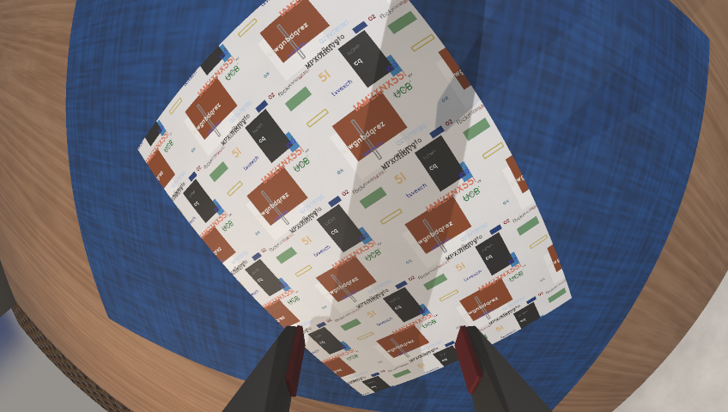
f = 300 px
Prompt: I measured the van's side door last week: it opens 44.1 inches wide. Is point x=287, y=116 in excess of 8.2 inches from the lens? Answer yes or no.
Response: No

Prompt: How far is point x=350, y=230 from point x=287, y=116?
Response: 3.2 inches

